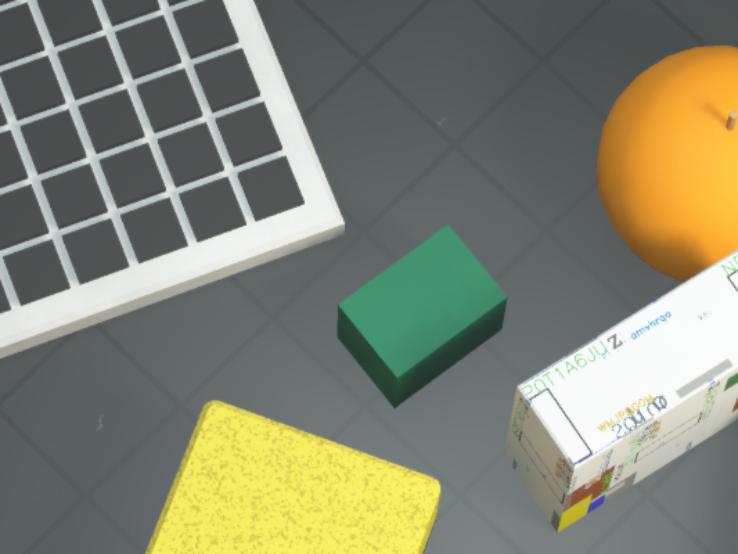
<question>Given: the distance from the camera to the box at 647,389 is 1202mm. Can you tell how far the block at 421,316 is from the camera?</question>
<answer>Approx. 1257mm.</answer>
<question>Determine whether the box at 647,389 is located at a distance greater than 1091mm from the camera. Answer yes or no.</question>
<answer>Yes.</answer>
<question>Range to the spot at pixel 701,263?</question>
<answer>Approx. 1253mm.</answer>
